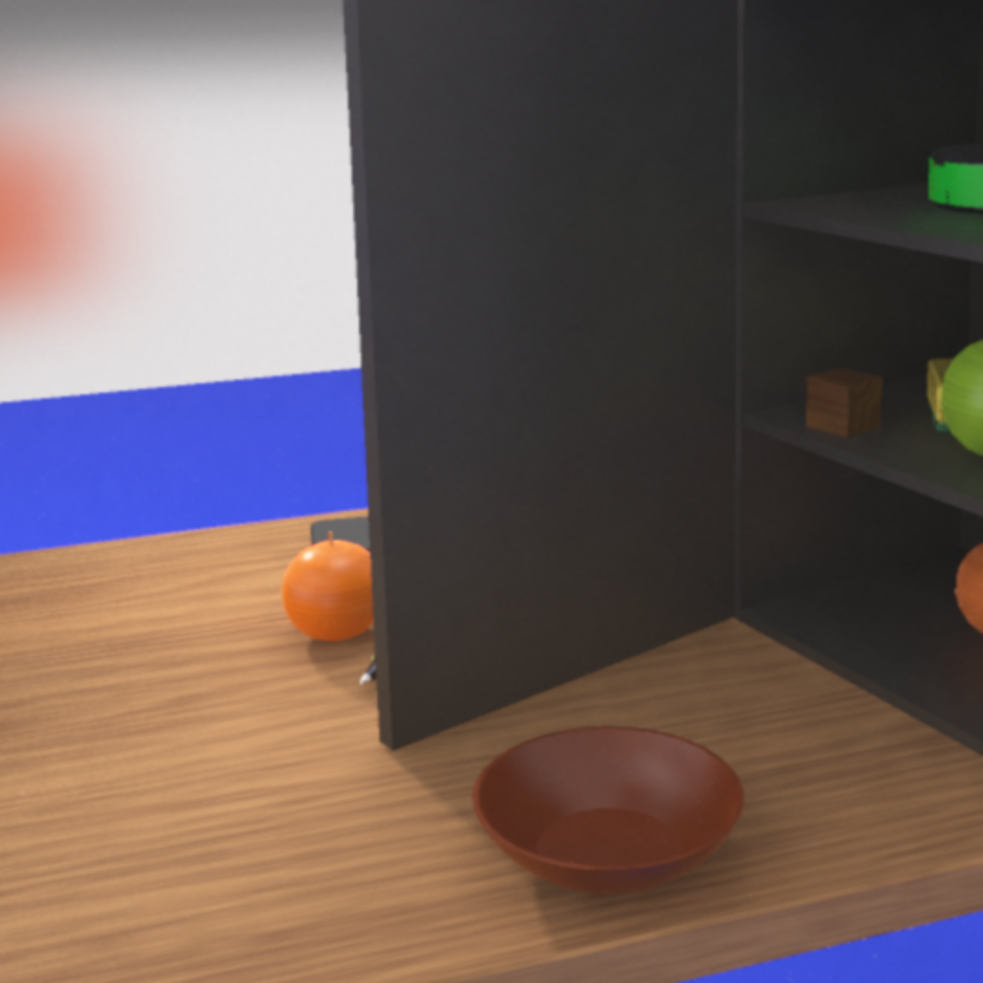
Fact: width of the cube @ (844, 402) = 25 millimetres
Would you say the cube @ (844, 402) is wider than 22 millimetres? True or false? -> True
